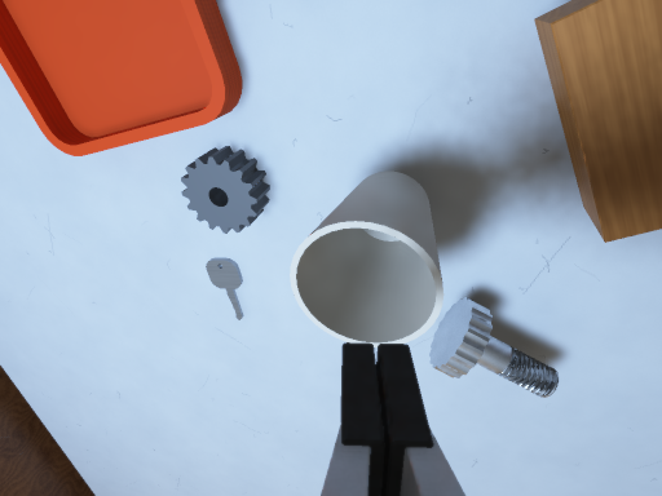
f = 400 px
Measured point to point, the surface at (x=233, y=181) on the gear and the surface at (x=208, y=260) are 90 mm apart.
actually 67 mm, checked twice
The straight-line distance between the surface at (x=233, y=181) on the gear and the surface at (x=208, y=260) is 67 mm.
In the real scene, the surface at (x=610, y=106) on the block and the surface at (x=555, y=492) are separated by 246 mm, point to point.
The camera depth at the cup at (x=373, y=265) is 171 mm.
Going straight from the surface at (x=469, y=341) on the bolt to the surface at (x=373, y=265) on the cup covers 51 mm.
